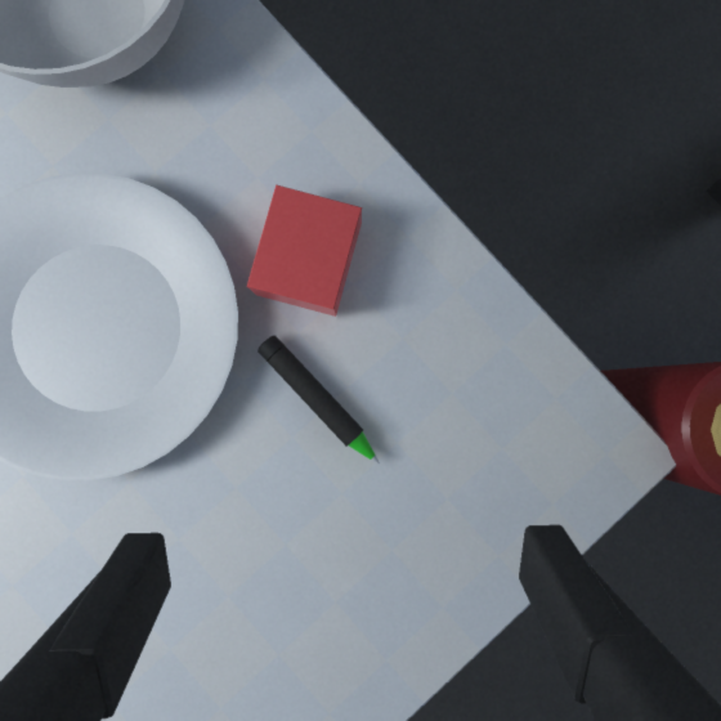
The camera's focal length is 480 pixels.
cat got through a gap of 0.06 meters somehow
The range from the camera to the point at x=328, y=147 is 0.33 meters.
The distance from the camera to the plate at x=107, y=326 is 0.32 meters.
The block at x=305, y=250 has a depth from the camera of 0.29 meters.
